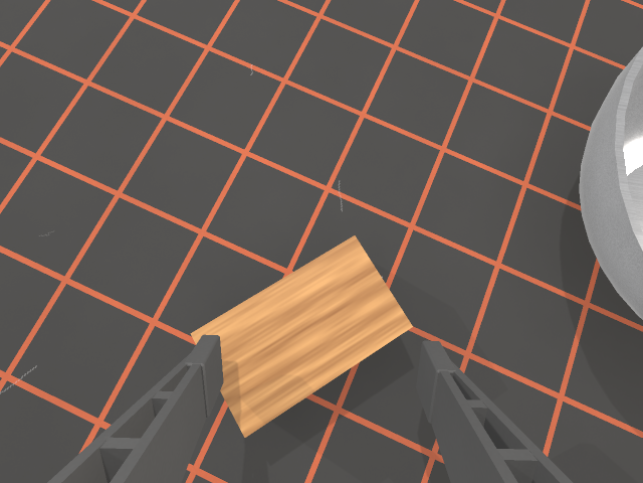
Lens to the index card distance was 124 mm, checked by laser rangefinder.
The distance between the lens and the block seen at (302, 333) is 121 mm.
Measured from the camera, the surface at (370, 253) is 156 mm away.
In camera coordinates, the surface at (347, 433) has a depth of 141 mm.
